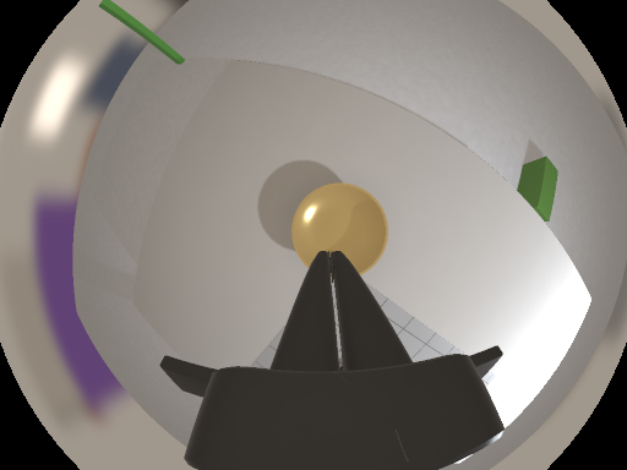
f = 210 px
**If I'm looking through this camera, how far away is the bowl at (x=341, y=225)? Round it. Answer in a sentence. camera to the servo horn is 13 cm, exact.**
The depth of the bowl at (x=341, y=225) is 26 cm.

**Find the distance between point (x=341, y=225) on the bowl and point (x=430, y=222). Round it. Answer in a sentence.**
The vector from point (x=341, y=225) on the bowl to point (x=430, y=222) has a length of 12 cm.

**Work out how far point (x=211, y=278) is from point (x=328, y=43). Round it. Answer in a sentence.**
Between point (x=211, y=278) and point (x=328, y=43), the distance is 176 cm.

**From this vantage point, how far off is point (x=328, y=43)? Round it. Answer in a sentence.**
Seen from the camera, point (x=328, y=43) lies at a depth of 110 cm.

